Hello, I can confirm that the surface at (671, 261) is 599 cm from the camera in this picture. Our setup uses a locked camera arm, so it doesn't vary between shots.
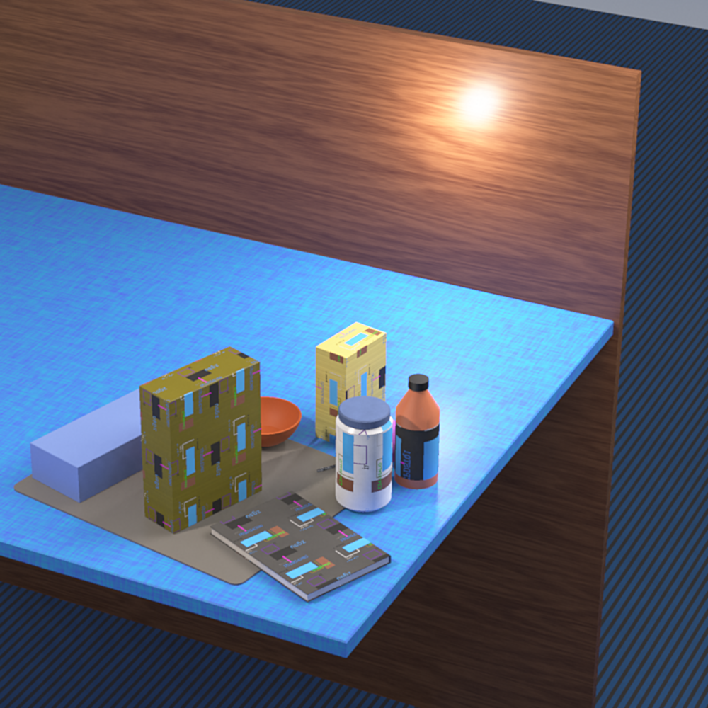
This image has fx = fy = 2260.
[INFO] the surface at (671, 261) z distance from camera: 599 cm
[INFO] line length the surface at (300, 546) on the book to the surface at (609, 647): 151 cm
